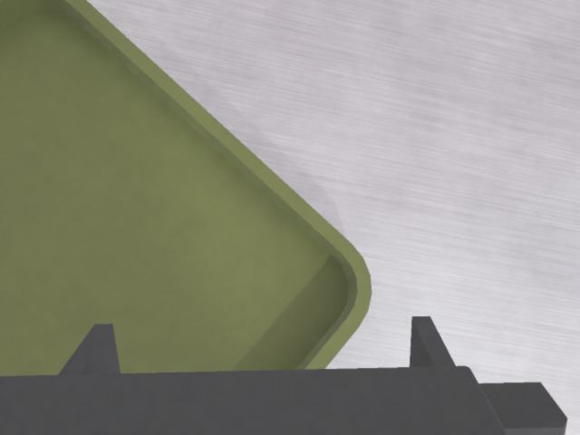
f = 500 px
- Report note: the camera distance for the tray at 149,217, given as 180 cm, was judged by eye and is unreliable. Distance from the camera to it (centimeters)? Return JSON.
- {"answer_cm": 23.7}
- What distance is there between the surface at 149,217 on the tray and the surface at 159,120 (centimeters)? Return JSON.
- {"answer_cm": 4.9}
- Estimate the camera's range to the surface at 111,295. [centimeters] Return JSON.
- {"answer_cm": 22.8}
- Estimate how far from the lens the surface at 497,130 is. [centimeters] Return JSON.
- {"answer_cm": 28}
